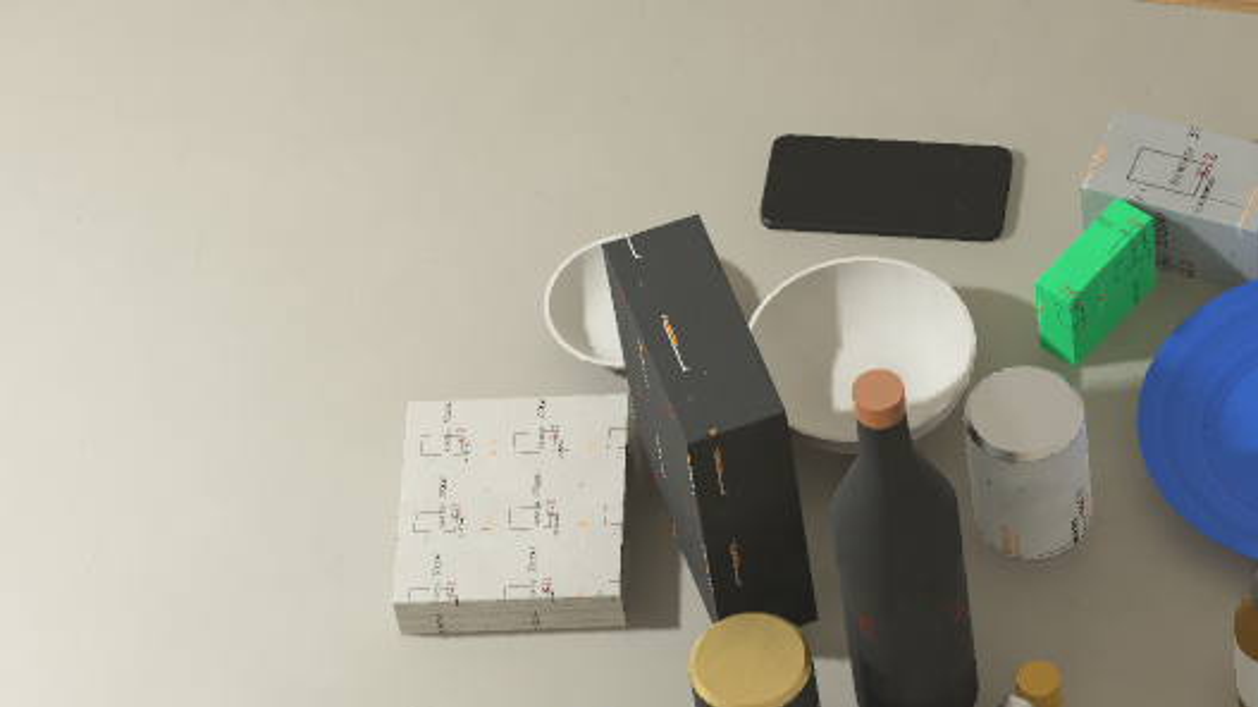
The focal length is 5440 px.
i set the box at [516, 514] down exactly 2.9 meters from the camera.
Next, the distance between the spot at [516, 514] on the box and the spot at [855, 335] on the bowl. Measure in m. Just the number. 0.22
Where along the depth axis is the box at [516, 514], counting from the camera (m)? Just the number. 2.9
